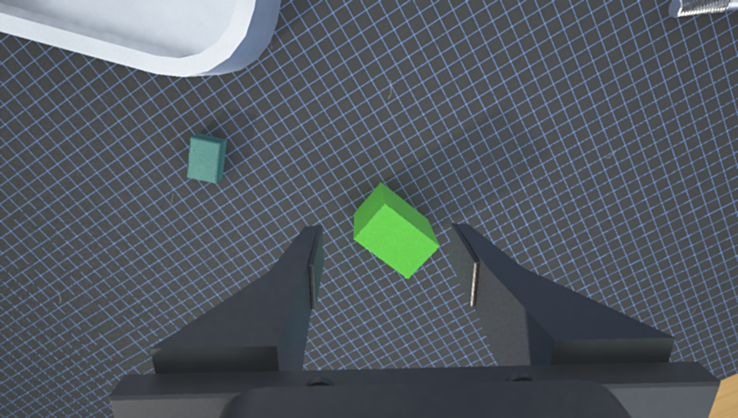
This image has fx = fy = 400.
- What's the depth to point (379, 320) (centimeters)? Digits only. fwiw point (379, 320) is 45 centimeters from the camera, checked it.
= 45
